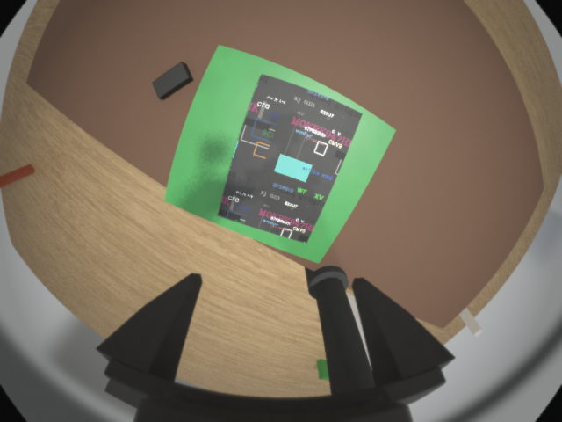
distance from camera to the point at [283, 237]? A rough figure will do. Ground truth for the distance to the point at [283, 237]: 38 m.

38 m can't be right. It looks like about 38 cm.

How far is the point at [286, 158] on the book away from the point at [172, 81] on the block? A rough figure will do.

Approx. 23 cm

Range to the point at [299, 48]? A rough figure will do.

Approx. 25 cm

